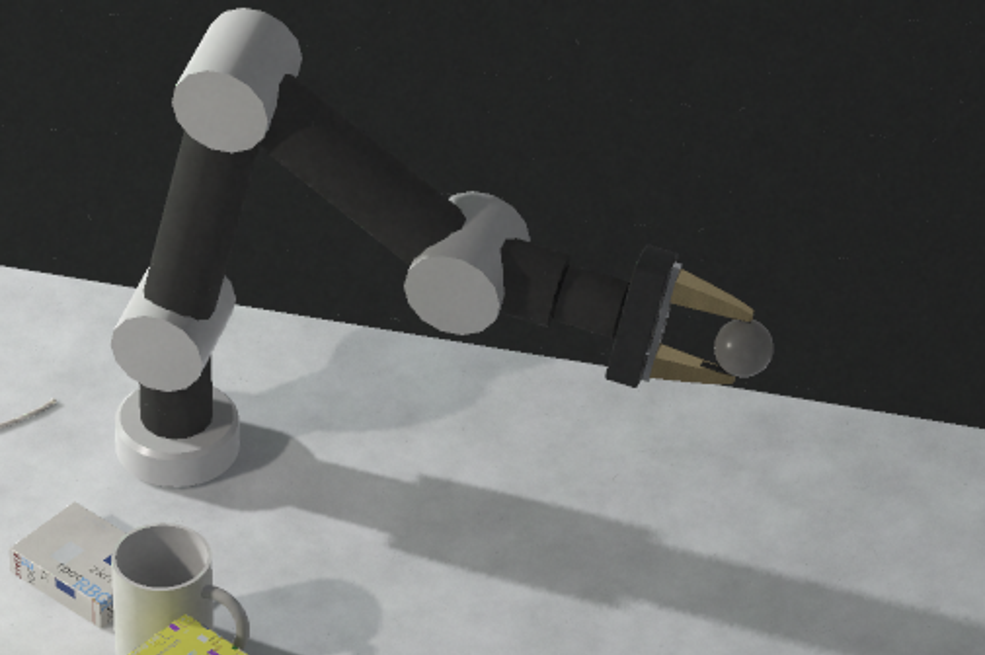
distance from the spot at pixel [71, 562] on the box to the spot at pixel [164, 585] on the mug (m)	0.08
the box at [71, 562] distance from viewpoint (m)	3.89
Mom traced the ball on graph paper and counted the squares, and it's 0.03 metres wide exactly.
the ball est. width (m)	0.03
